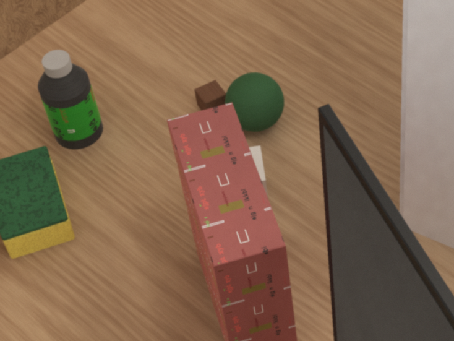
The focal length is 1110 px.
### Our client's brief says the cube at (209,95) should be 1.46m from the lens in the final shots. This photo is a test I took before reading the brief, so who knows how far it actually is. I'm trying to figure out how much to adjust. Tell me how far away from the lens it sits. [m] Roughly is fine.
1.27m.

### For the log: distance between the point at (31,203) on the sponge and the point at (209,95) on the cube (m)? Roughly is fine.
0.24m.

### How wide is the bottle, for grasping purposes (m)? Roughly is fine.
0.06m.

